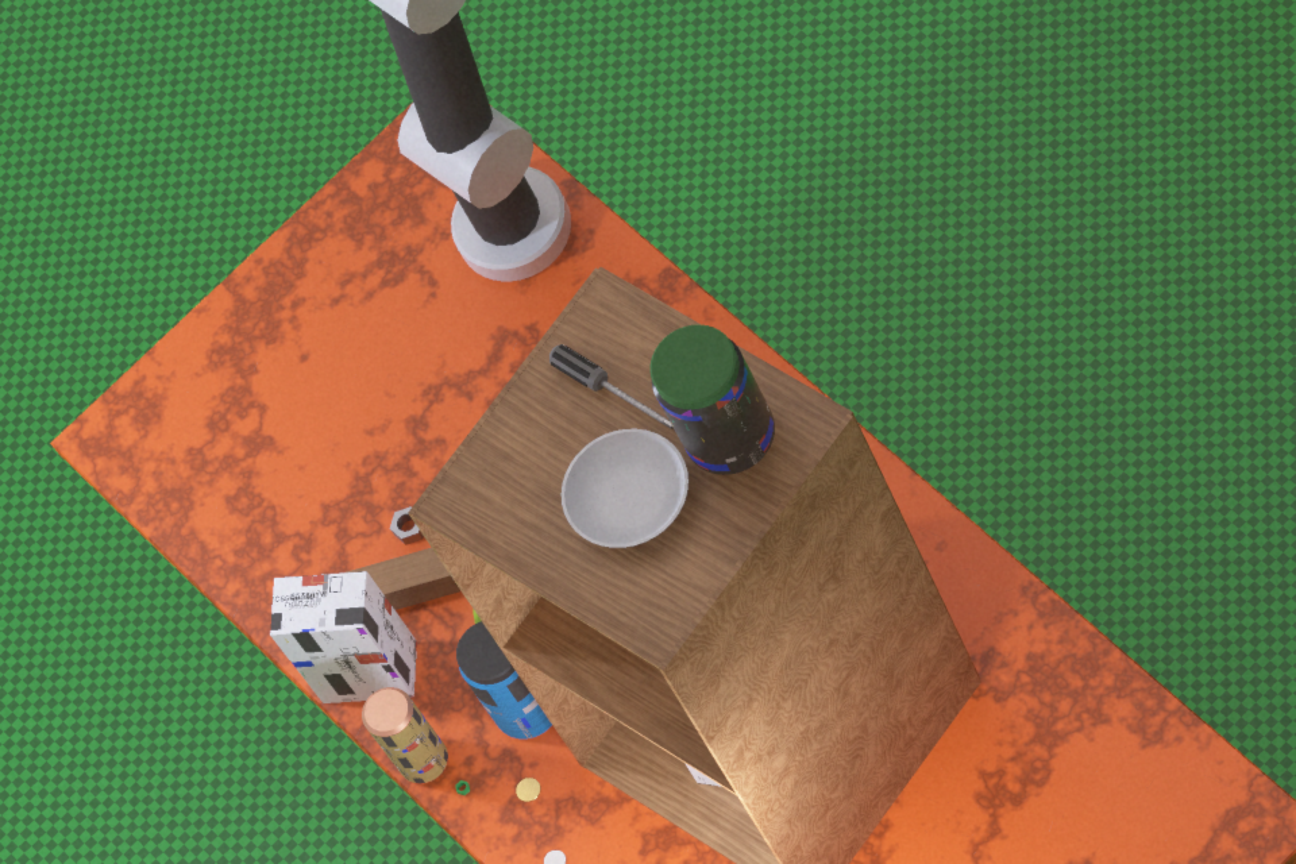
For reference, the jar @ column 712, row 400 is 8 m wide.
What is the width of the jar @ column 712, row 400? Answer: 8 m can't be right. It looks like about 8 centimeters.
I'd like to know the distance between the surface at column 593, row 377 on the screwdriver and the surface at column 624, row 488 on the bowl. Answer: approx. 11 centimeters
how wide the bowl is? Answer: approx. 11 centimeters
